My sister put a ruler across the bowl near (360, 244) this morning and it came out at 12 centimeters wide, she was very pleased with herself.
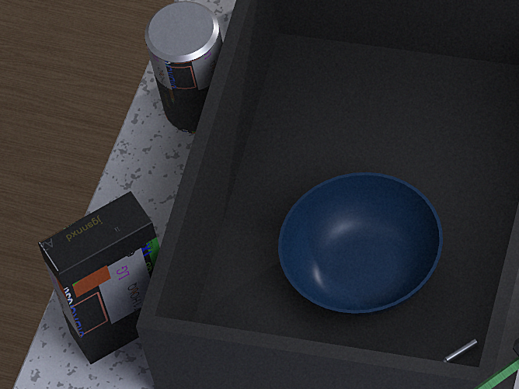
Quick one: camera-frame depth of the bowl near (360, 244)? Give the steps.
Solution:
Real size ≈ 12.0 cm (your figure)
Edge pixels: (305, 298), (416, 188)
Size in the image = sqrt((416 - 305)^2 + (298 - 188)^2) = 156 px
Focal length ≈ 2900 px
Depth = focal length * real size / size in the image = 2900 * 12.0 / 156 = 223.1 cm
